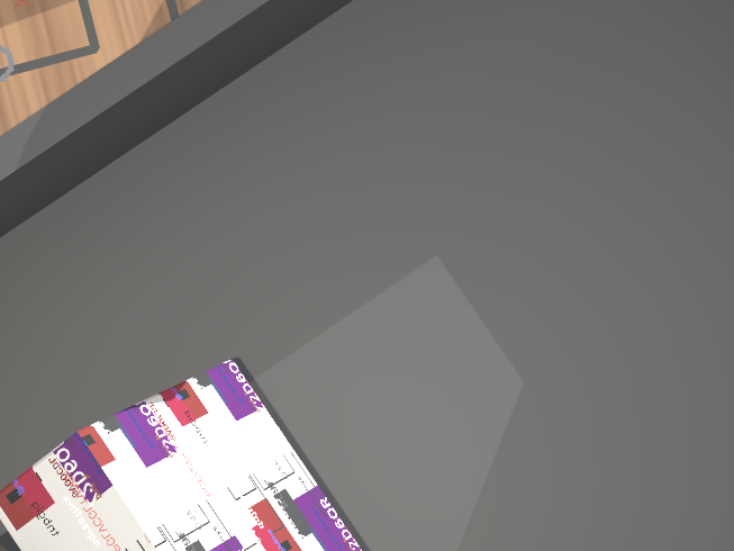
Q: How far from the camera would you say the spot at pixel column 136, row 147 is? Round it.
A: 78 centimeters
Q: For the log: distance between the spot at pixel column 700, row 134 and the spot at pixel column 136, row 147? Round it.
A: 18 centimeters
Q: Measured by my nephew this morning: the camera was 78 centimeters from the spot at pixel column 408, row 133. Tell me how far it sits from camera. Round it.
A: 78 centimeters
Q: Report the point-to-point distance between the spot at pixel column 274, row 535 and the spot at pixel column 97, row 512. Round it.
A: 6 centimeters
